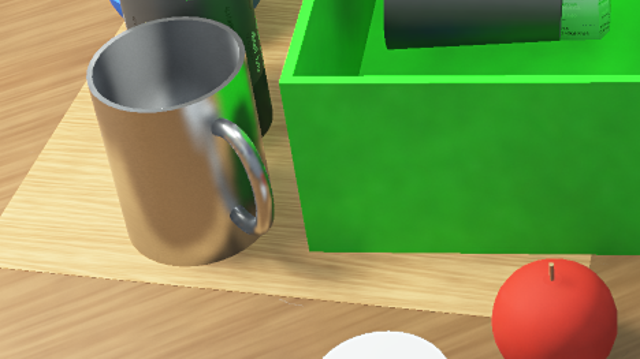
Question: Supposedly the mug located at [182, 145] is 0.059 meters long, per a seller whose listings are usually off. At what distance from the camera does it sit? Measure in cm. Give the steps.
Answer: Physical size: about 13.9 cm
Edges: (154, 20), (214, 261)
Size in pixels = sqrt((214 - 154)^2 + (261 - 20)^2) = 248 px
Focal length: about 1580 px
Depth = focal length * physical size / size in pixels = 1580 * 13.9 / 248 = 88.6 cm
